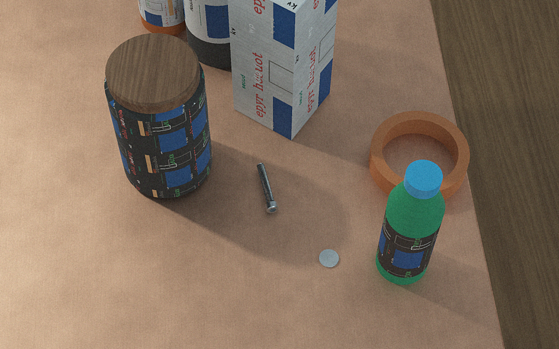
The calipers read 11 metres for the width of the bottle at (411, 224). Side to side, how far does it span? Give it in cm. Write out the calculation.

11 metres can't be right, so I'll go by the picture.
Depth ≈ 77.7 cm
Opposite edges: (384, 216), (439, 228)
Apparent size = √((439 - 384)² + (228 - 216)²) = 56 px
Focal length ≈ 910 px
Real size = depth × apparent size / focal length = 77.7 × 56 / 910 = 4.8 cm
